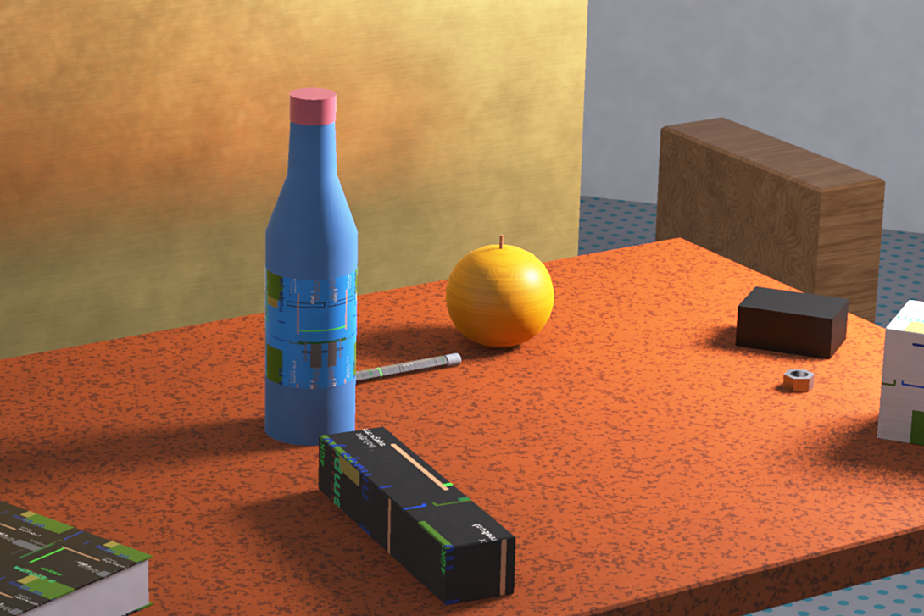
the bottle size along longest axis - 0.24 m.
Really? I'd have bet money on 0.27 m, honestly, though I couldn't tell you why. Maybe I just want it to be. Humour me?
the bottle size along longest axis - 0.24 m.
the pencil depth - 2.13 m.
